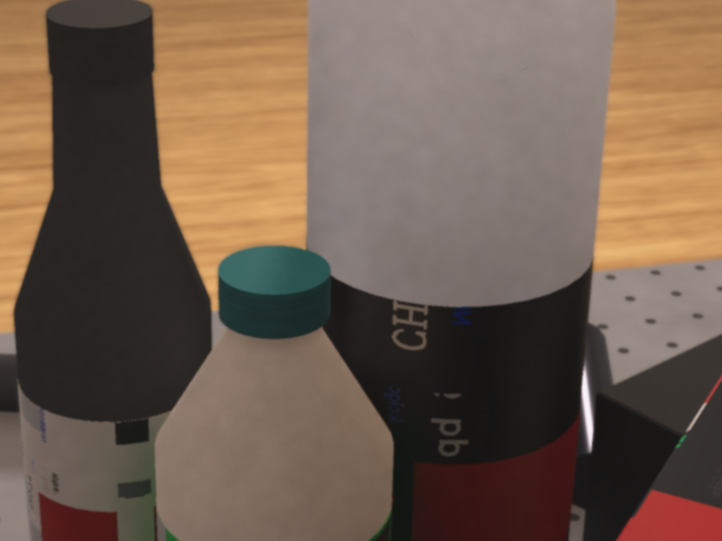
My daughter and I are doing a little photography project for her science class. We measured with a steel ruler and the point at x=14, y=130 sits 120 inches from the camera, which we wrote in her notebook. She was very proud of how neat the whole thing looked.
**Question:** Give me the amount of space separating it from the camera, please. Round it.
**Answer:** 120 inches

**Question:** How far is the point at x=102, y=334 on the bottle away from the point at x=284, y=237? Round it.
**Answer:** about 86 inches

